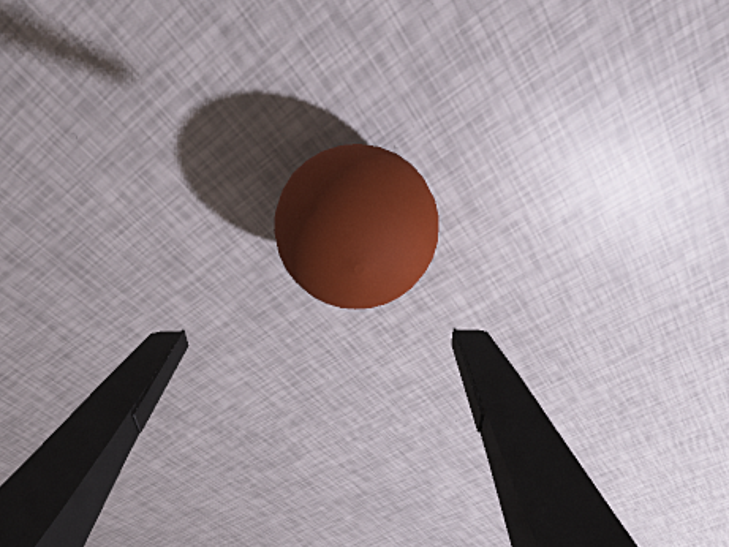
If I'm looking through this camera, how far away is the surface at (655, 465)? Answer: approx. 321 mm
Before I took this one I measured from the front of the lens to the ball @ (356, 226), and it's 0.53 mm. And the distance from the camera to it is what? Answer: I think there's been a mix-up: it looks like 137 mm, not 0.53 mm.
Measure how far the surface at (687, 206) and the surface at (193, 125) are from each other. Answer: approx. 239 mm
